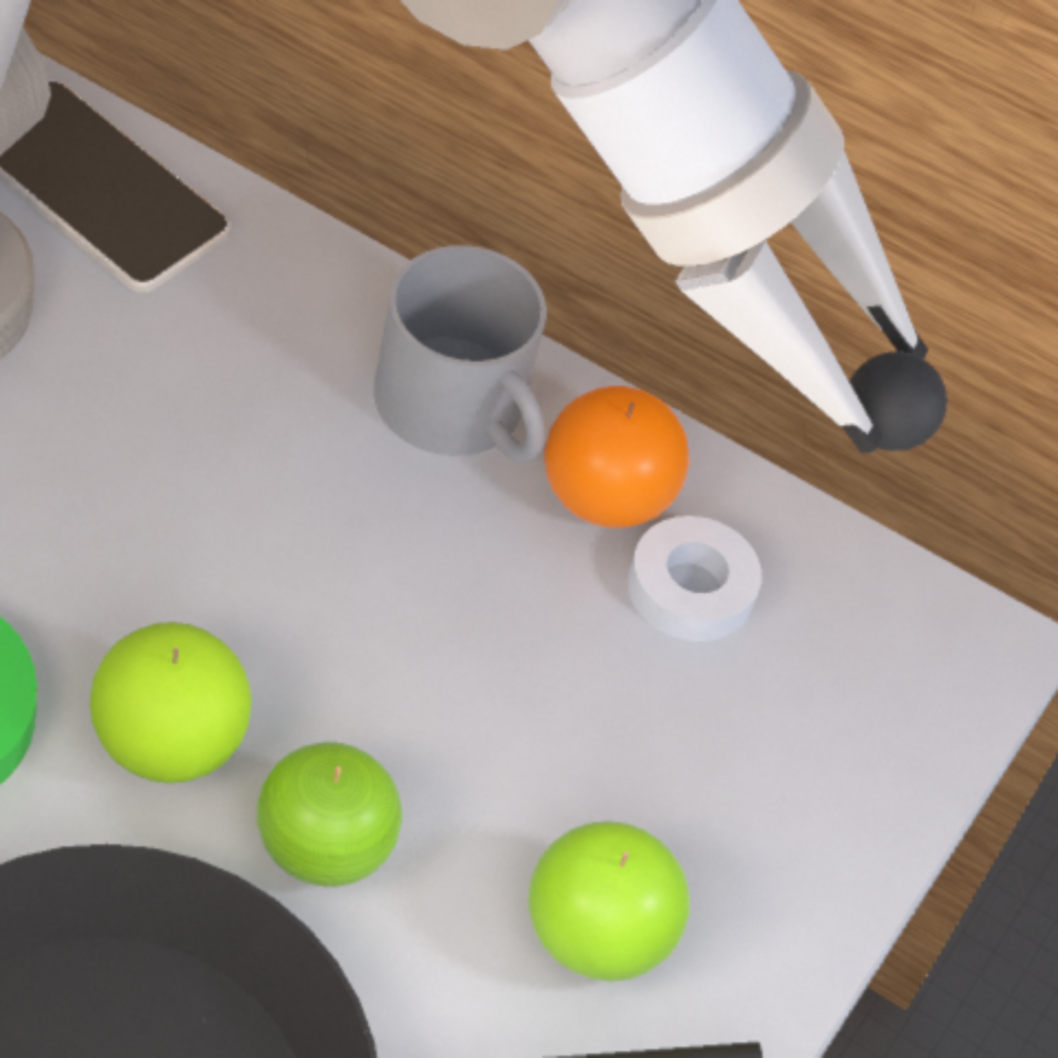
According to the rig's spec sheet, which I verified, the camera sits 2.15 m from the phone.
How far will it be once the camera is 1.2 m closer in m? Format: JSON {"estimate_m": 0.95}
